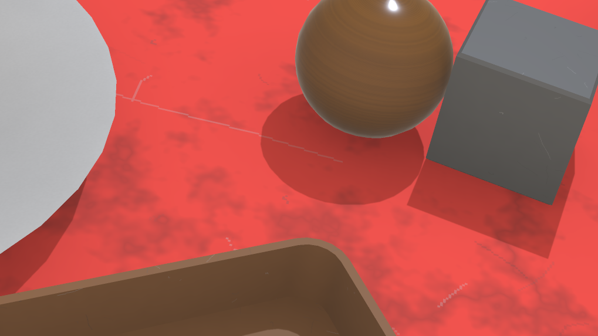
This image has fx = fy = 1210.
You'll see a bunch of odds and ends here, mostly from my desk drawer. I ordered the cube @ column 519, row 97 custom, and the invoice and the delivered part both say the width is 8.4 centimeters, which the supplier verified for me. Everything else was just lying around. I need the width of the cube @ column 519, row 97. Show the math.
Physical span ≈ 8.4 cm (from the question)
So the width is 8.4 cm.
